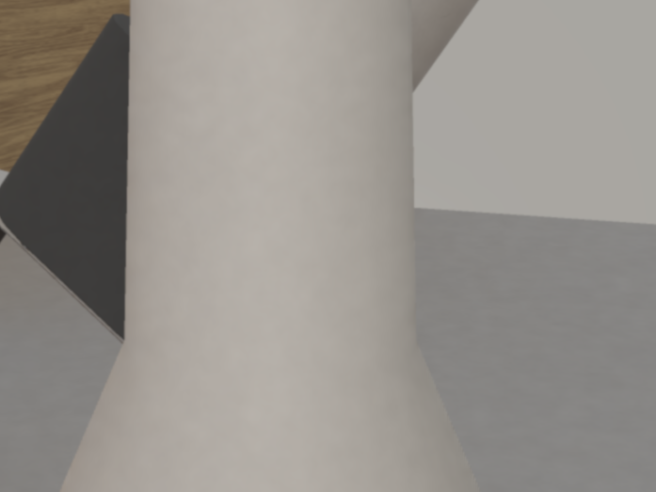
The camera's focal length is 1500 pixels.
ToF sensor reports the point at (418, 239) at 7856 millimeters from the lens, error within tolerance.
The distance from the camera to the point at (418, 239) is 7856 millimeters.
